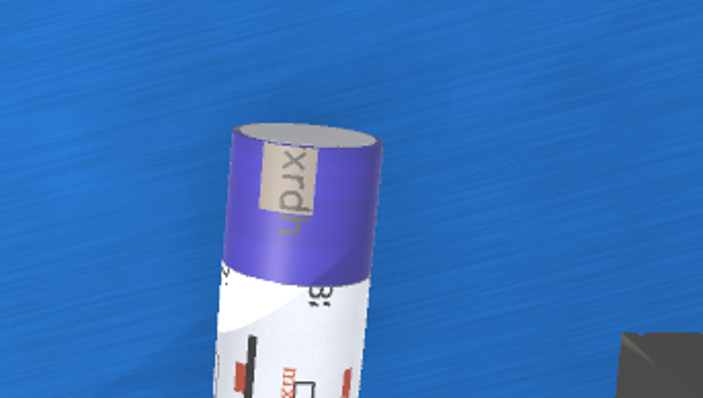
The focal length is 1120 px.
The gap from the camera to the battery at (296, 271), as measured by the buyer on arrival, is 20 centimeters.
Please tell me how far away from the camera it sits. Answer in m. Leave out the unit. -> 0.2
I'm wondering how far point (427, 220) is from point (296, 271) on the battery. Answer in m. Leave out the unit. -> 0.041
